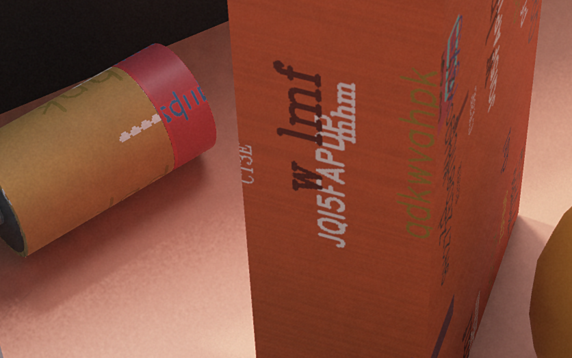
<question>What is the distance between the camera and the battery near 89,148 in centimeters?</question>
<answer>47.3 cm</answer>
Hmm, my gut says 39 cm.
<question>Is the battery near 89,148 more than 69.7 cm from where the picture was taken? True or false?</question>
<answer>False</answer>
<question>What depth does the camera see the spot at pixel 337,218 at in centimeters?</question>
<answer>36.1 cm</answer>
